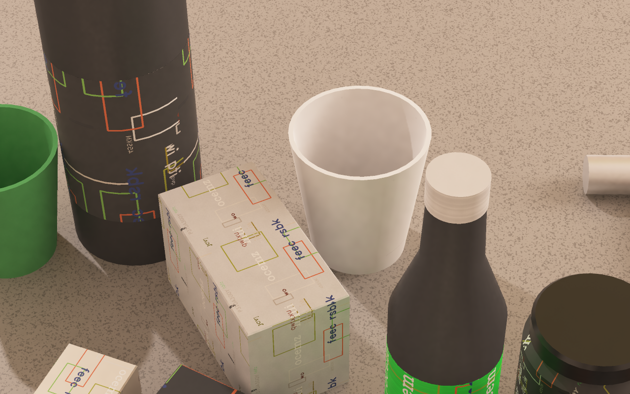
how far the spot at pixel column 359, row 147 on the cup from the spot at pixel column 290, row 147 3.6 inches.
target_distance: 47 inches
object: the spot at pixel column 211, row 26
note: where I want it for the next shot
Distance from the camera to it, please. 43.7 inches.
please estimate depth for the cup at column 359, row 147 36.5 inches.
